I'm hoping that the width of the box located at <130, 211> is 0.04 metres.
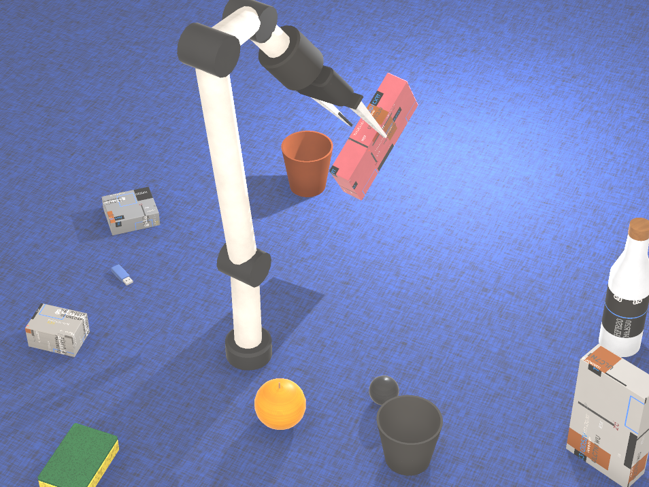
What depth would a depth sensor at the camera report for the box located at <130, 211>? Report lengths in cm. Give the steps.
True size ~ 8.4 cm
Edge pixels: (106, 216), (155, 205)
Size in pixels = sqrt((155 - 106)**2 + (216 - 205)**2) = 50 px
Focal length ~ 1410 px
Depth = focal length * true size / size in pixels = 1410 * 8.4 / 50 = 236.9 cm
